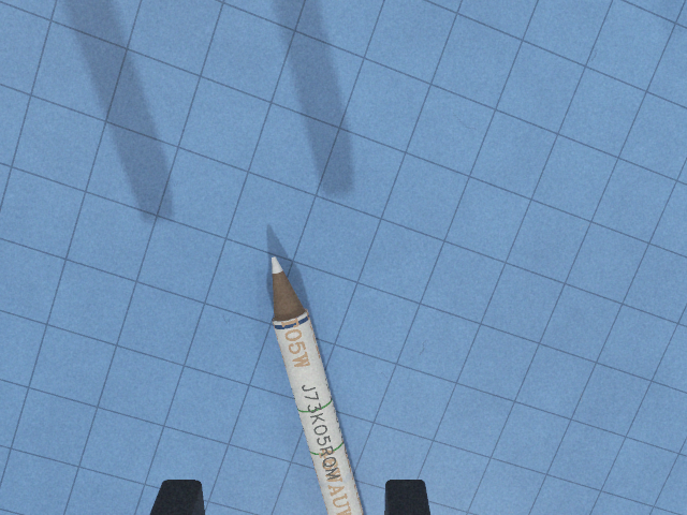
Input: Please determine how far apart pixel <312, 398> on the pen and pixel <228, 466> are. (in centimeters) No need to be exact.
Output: about 3 cm
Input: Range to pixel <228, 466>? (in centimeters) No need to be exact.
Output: about 16 cm
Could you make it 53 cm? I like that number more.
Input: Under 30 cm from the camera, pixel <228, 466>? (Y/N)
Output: Y
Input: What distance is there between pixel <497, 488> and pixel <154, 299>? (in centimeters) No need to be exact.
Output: about 11 cm
